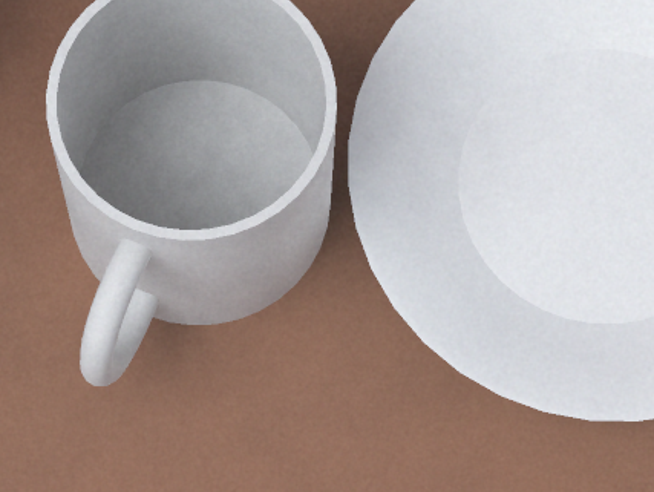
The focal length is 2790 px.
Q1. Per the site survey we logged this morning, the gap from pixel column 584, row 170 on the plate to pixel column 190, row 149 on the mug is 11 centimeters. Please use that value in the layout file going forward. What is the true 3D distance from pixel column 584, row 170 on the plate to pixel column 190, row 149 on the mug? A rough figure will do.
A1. 11 centimeters

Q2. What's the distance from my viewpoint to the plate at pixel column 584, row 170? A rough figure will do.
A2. 78 centimeters

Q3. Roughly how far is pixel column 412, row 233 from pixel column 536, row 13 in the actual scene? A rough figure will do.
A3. 7 centimeters

